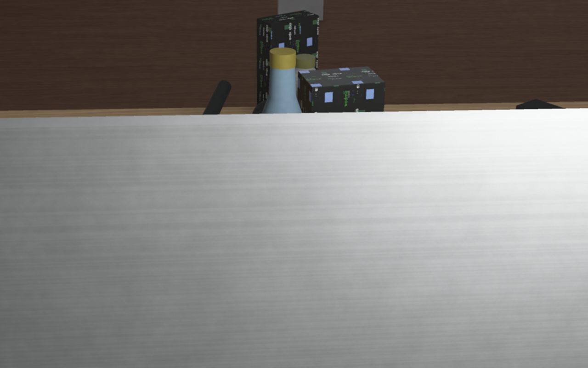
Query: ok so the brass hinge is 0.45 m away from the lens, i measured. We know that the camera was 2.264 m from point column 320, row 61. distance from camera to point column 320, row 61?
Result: 2.264 m.
